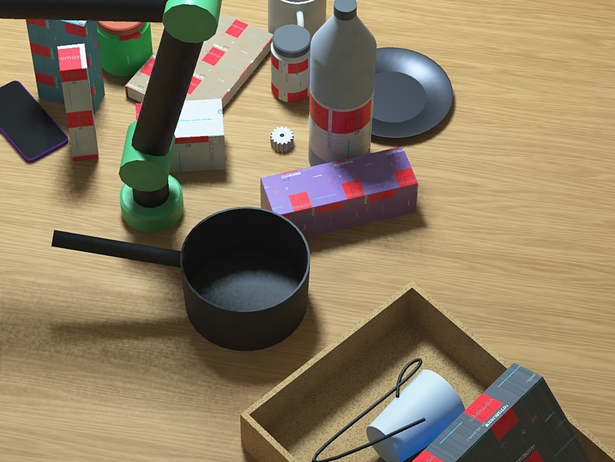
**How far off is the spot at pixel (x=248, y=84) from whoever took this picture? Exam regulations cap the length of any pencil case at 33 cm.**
About 255 cm

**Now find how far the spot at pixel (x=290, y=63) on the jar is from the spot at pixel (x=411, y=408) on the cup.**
About 59 cm

